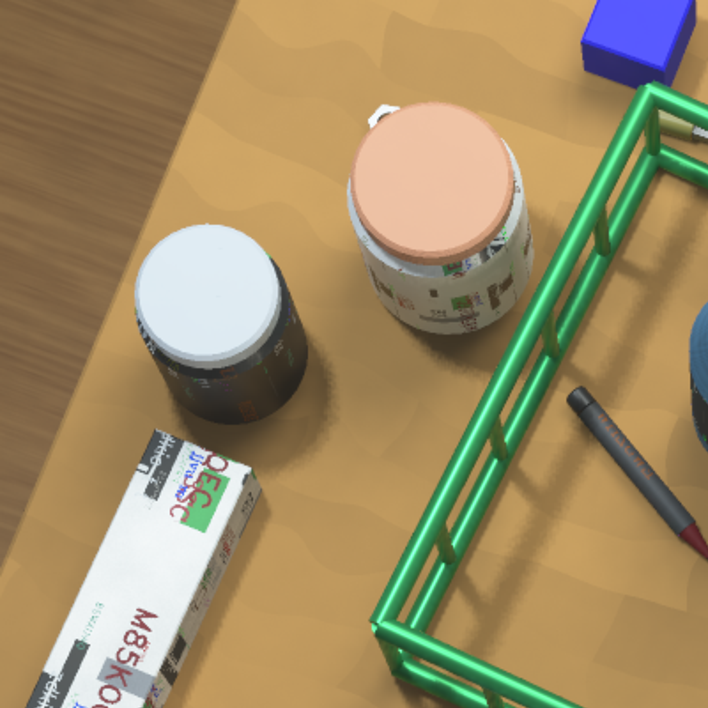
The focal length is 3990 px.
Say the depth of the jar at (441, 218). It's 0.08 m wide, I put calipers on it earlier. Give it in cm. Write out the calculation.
Real size = 8.0 cm (given)
Endpoints: (357, 234), (524, 201)
Size in the image = √((524 - 357)² + (234 - 201)²) = 170 px
Depth = focal length × real size / size in the image = 3990 × 8.0 / 170 = 187.8 cm
